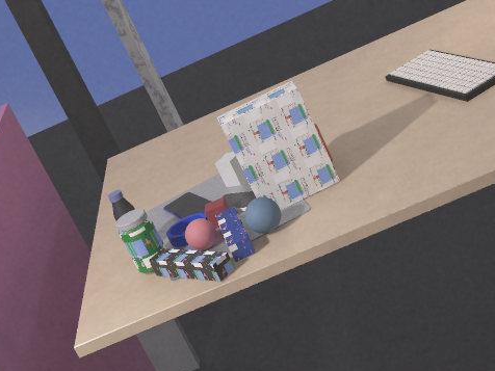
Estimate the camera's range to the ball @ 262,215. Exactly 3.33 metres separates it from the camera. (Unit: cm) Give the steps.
Distance ~ 333.0 cm (given)
No estimate is needed, so the answer is 333.0 cm.
